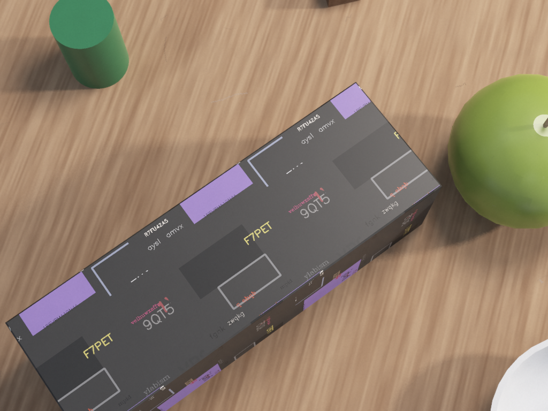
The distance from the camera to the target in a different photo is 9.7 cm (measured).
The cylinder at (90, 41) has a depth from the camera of 49.7 cm.
